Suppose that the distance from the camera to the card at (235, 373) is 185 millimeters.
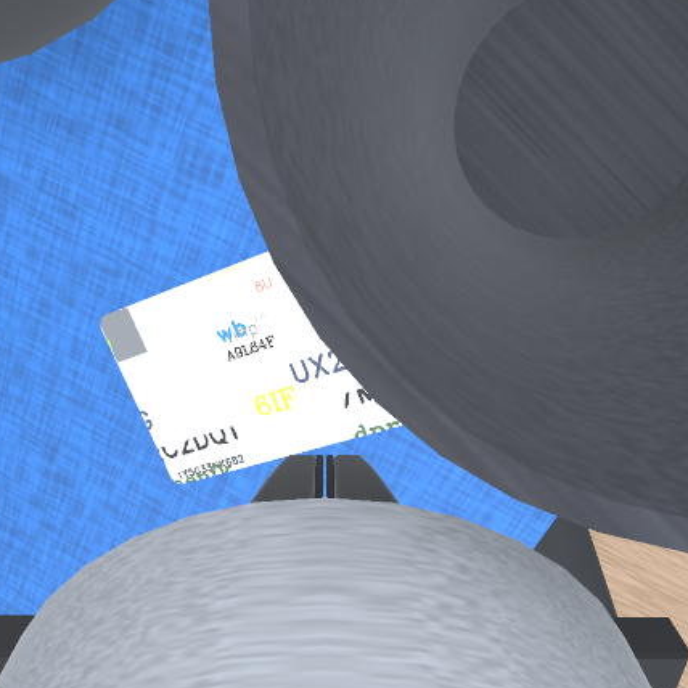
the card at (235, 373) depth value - 185 millimeters.
